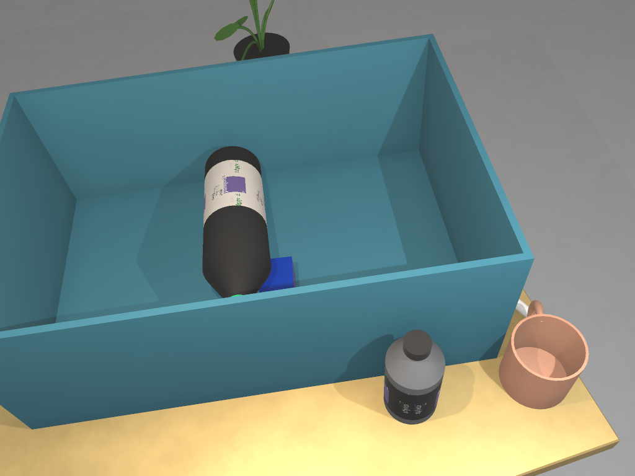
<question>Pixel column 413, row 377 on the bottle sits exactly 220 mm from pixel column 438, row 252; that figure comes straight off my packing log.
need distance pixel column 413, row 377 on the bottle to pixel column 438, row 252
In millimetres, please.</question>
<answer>No need to estimate: it's 220 mm.</answer>
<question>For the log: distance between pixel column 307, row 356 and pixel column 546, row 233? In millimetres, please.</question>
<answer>Straight line: 1075 mm.</answer>
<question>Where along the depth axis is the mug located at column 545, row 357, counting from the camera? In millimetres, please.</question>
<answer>That's 585 mm.</answer>
